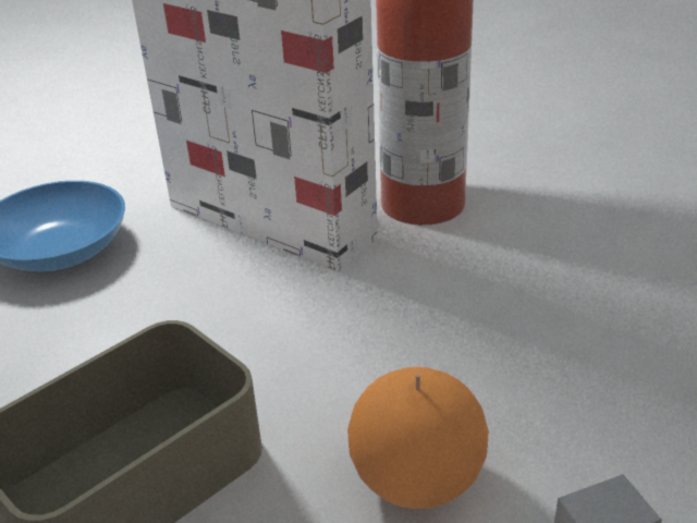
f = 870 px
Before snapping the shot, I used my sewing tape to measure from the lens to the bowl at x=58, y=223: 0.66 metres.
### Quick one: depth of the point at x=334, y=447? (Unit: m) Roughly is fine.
0.47 metres

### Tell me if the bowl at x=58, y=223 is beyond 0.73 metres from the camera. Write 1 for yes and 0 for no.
0

